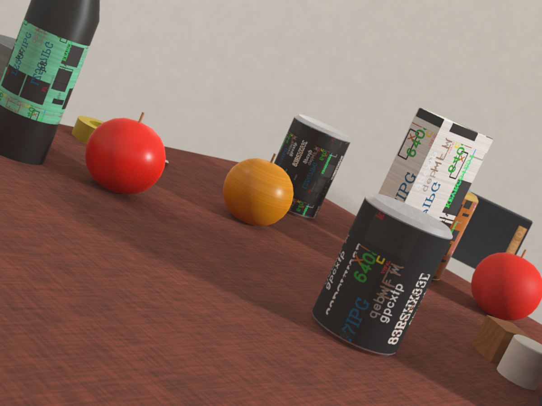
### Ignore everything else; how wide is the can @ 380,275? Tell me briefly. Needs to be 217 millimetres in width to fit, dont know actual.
The width across the can @ 380,275 works out to 72 millimetres.

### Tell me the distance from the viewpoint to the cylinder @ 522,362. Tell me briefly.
In camera coordinates, the cylinder @ 522,362 has a depth of 769 millimetres.

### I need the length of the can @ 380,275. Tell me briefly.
The overall length of the can @ 380,275 works out to 121 millimetres.

